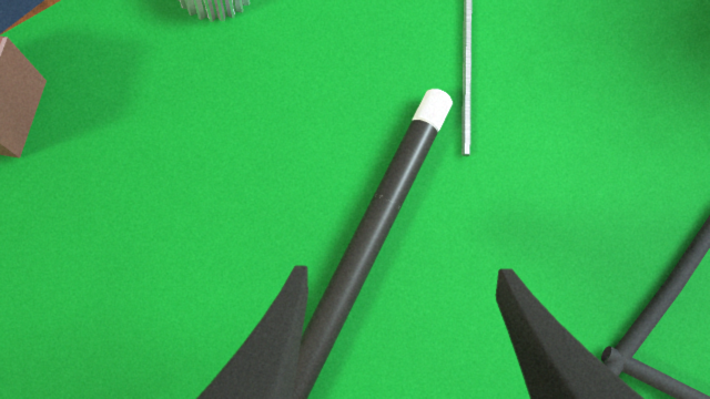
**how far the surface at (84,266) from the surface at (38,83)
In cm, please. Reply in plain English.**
The direct distance between the surface at (84,266) and the surface at (38,83) works out to 6.5 cm.

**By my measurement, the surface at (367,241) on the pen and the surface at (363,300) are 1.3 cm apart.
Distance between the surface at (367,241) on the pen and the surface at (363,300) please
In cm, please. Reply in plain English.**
The surface at (367,241) on the pen and the surface at (363,300) are 1.3 cm apart.

